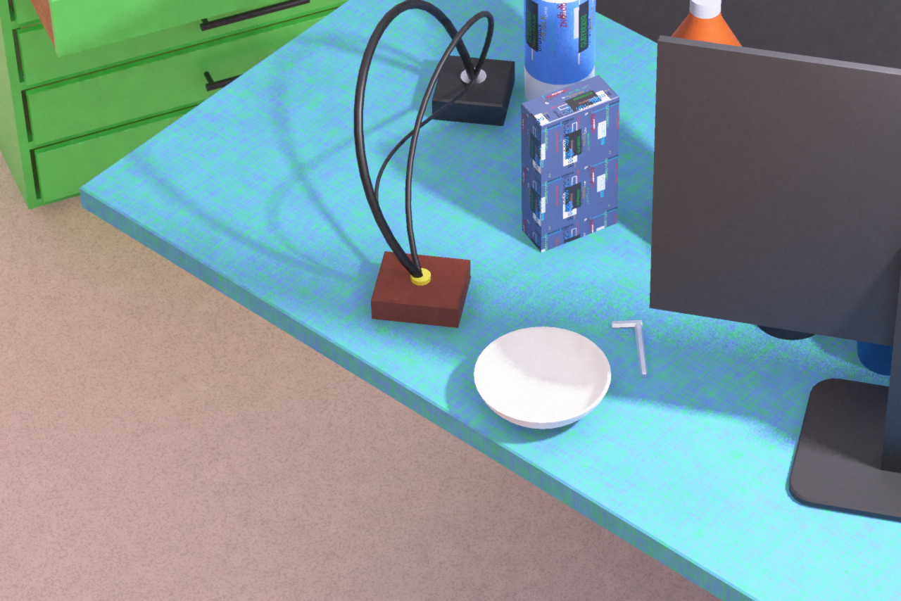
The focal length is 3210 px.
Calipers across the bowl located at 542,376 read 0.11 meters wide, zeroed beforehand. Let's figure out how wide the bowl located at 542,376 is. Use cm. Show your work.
Actual size = 11.0 cm (your figure)
Answer: 11.0 cm
